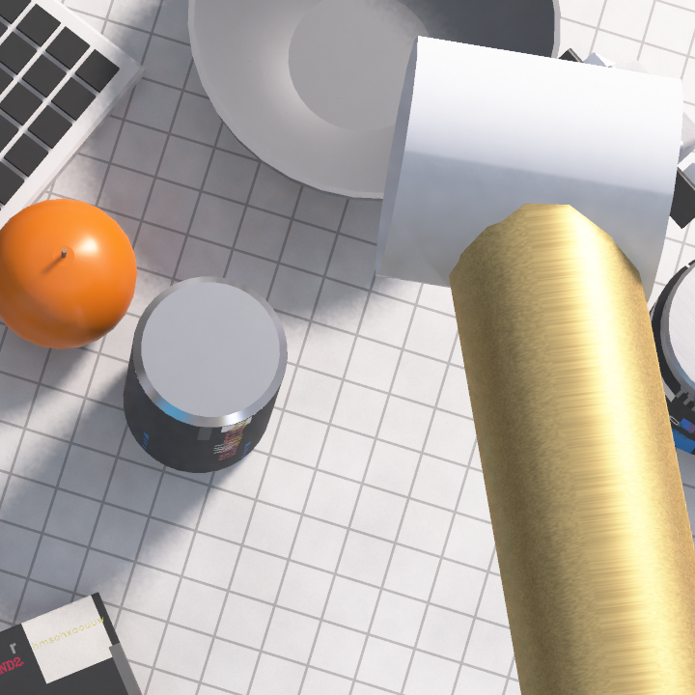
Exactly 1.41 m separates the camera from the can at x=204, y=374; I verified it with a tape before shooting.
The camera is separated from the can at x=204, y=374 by 1.41 m.
